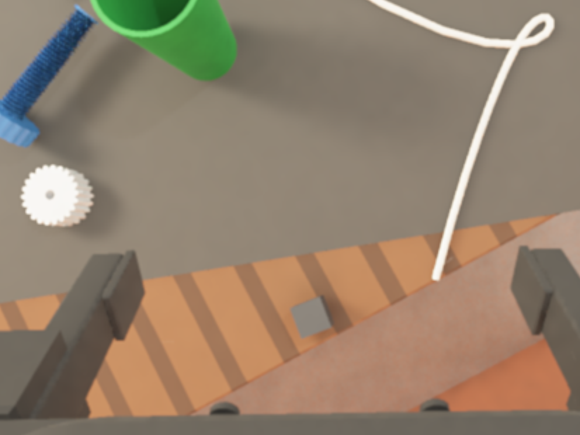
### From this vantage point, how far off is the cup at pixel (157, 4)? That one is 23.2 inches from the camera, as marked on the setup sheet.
The stated value is 23.2 inches.

